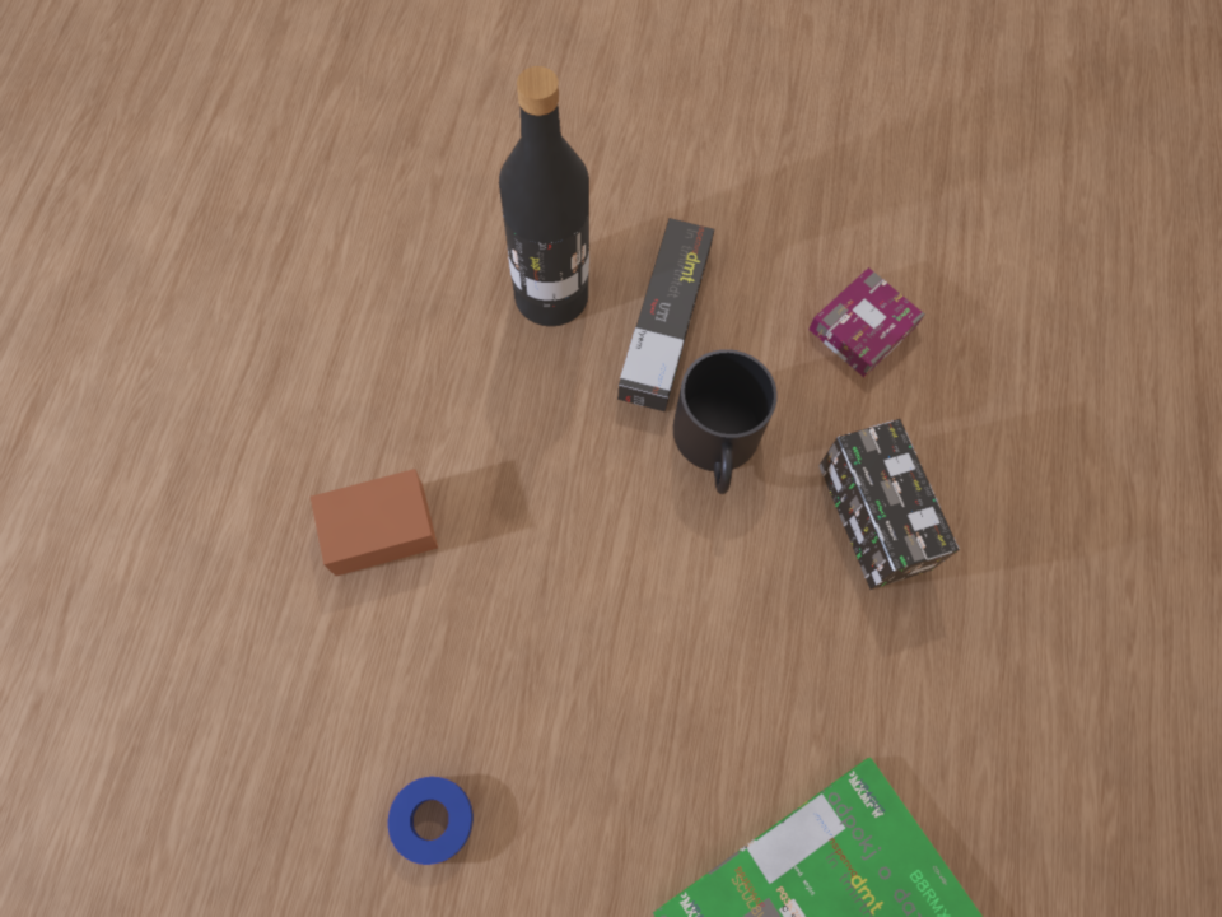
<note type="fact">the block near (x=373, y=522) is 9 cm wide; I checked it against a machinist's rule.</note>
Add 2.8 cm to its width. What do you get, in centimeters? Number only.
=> 11.8
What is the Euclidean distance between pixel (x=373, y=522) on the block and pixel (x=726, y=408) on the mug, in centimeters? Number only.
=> 32.2
